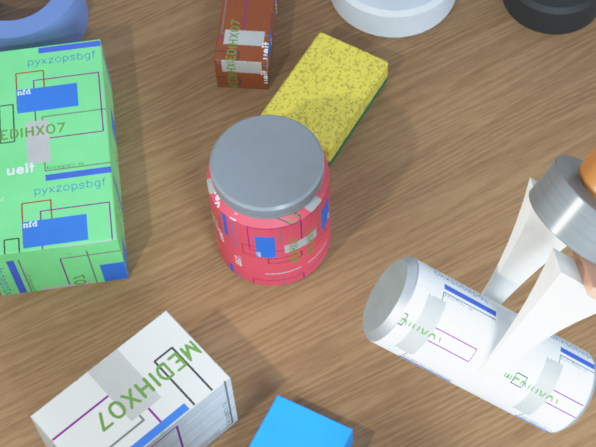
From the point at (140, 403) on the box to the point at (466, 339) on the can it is 10.3in.
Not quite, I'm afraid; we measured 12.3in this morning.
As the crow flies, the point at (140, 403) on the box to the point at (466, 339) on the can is 12.3in.
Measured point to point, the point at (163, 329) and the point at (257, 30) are 14in apart.
